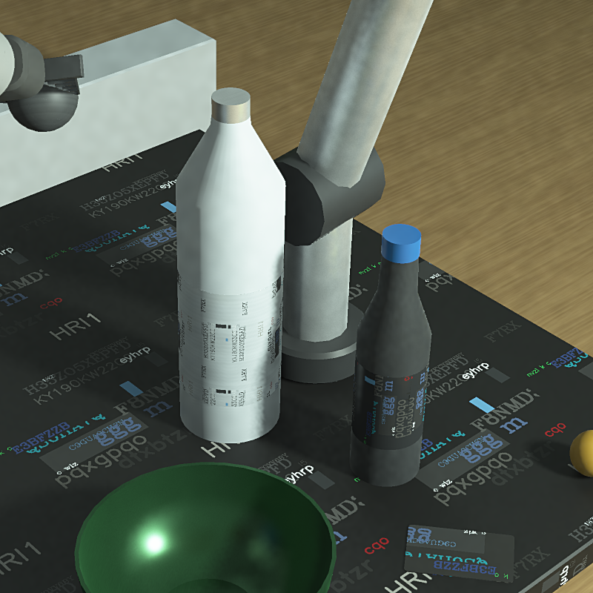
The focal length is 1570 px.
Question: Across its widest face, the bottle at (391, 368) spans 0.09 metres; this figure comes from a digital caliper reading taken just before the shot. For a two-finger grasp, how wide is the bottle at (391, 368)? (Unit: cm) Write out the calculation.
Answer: Physical size = 9.0 cm (your figure)
So the width is 9.0 cm.
